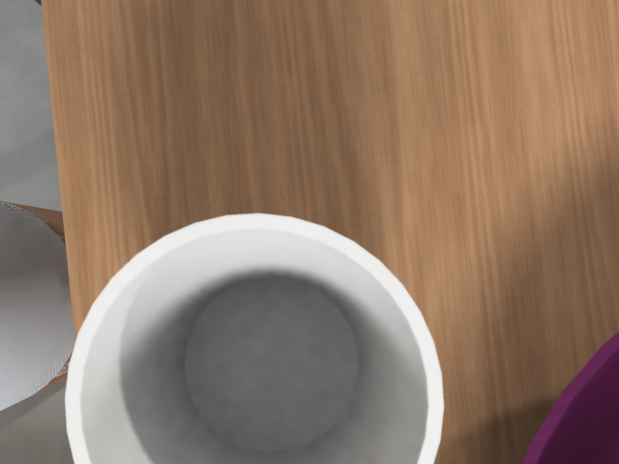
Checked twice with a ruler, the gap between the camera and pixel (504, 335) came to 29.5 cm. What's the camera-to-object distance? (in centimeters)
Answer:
29.5 cm.
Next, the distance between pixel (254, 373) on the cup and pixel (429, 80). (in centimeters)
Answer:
It comes to 8.2 cm.
